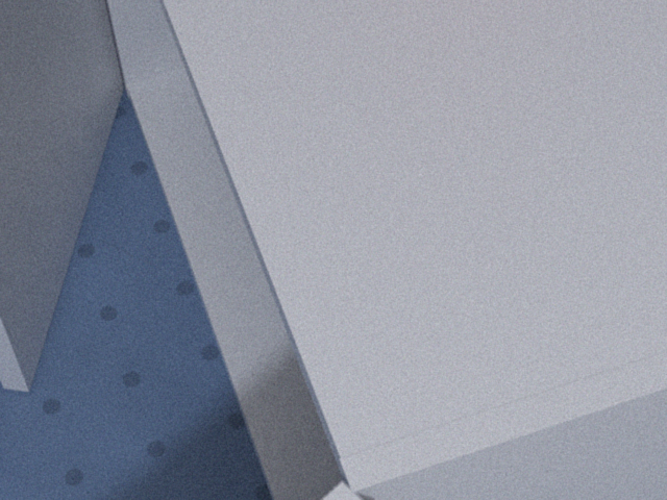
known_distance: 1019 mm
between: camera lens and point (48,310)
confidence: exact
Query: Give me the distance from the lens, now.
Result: 1019 mm.
